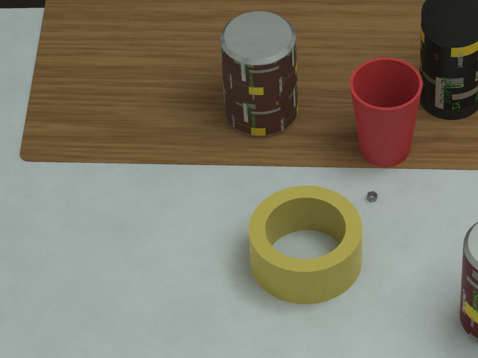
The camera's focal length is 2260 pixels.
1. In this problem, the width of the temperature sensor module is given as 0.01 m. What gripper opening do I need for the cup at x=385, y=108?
0.06 m
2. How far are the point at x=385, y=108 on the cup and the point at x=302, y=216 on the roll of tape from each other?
0.13 m
